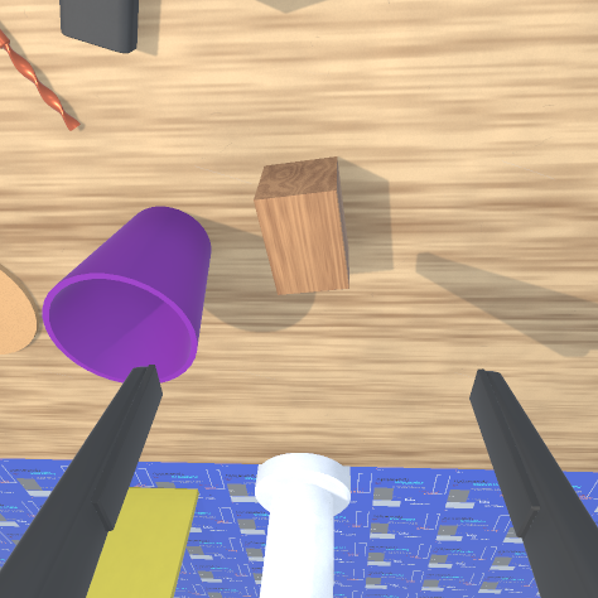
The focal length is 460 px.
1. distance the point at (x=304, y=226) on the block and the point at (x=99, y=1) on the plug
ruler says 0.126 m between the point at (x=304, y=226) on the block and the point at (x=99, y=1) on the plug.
Straight line: 0.126 m.
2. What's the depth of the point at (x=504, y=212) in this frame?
It's 0.256 m away.
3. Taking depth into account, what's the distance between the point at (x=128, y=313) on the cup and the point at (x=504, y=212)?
It comes to 0.221 m.
